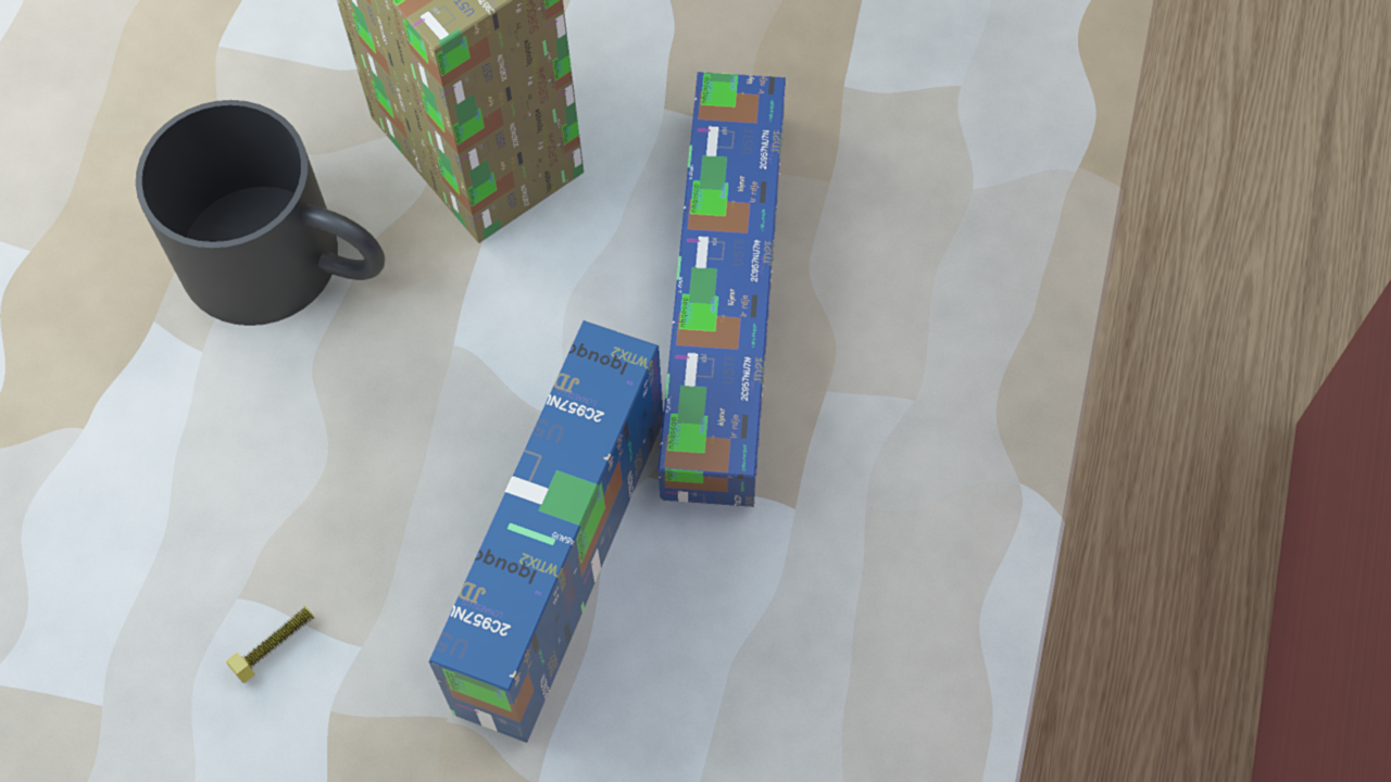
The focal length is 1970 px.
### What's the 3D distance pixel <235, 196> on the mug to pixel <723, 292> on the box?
0.261 meters

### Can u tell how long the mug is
0.11 meters

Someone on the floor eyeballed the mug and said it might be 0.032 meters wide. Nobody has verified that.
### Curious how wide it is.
0.078 meters

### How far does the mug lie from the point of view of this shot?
1.004 meters

